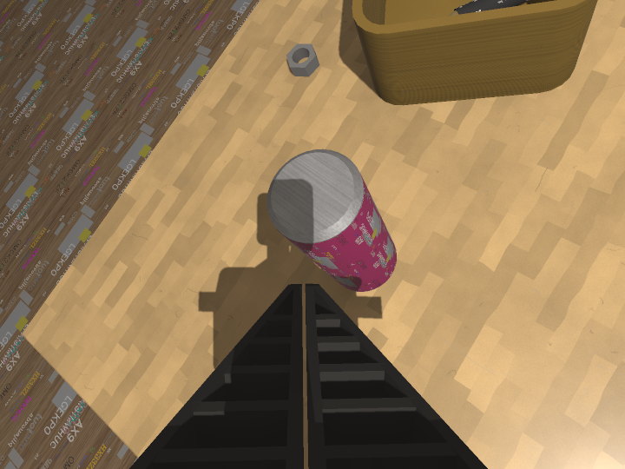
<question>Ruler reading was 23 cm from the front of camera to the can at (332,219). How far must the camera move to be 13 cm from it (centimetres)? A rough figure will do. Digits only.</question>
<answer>10</answer>
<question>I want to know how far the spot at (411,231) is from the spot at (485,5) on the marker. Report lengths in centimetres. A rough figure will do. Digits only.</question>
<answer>20</answer>
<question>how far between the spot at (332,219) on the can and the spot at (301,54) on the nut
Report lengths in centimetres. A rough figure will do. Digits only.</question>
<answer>26</answer>
